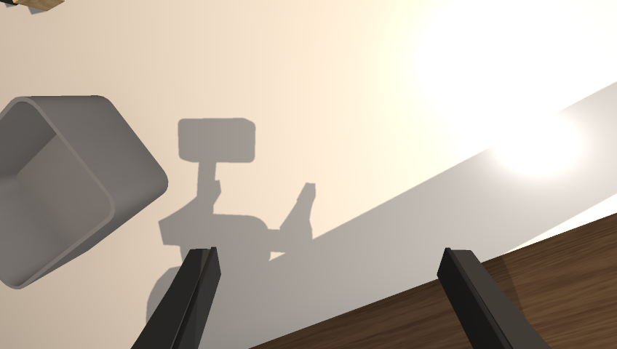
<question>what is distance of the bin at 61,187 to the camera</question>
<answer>It's roughly 37.7 centimeters from the lens.</answer>
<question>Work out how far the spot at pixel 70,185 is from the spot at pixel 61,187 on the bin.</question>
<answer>Looks like 1.5 centimeters.</answer>
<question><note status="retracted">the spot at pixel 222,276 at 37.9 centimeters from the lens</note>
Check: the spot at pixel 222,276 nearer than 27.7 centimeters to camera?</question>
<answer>No.</answer>
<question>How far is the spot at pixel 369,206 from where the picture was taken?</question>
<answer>Looks like 31.6 centimeters.</answer>
